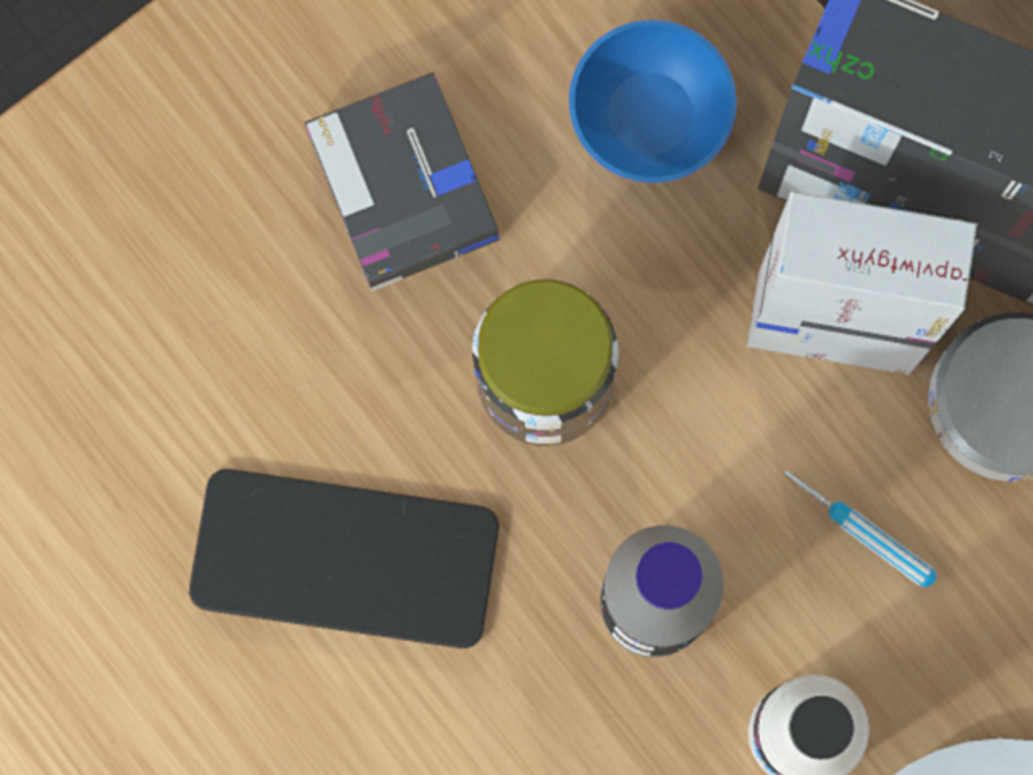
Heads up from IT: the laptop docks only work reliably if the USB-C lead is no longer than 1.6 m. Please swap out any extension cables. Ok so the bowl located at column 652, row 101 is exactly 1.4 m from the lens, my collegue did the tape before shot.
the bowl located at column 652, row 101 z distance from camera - 1.4 m
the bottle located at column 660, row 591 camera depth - 1.19 m
